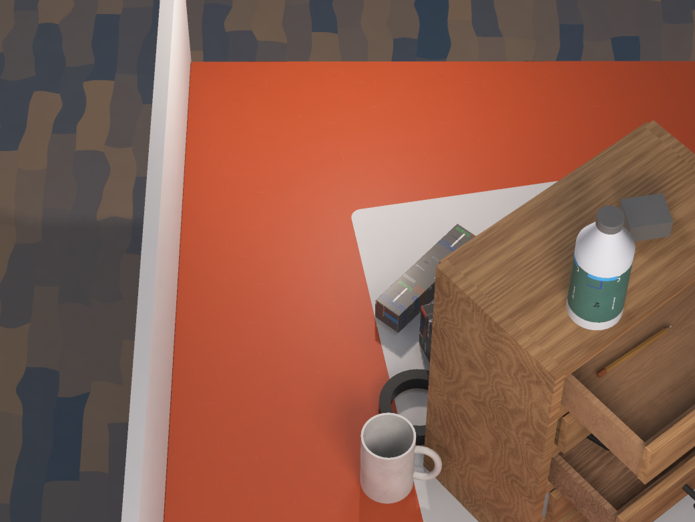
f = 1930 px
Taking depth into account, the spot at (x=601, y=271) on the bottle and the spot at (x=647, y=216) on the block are 0.18 m apart.
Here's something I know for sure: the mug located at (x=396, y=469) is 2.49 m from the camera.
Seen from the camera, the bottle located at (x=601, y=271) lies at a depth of 2.1 m.
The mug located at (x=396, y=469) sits 2.49 m from the camera.
